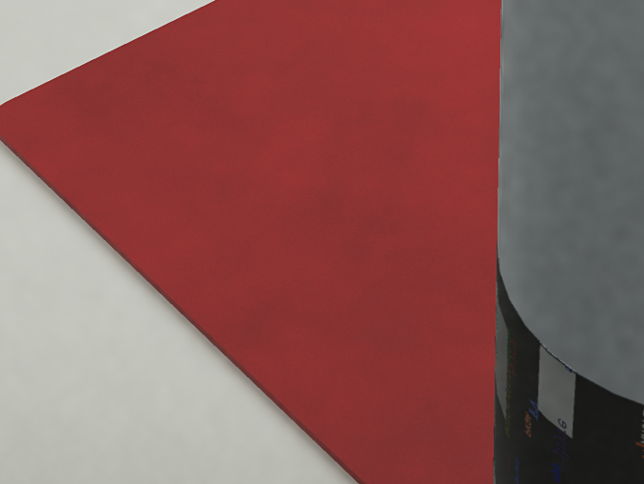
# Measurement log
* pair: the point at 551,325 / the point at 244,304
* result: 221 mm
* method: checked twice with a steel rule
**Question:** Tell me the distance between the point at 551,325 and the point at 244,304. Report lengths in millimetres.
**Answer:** 221 mm

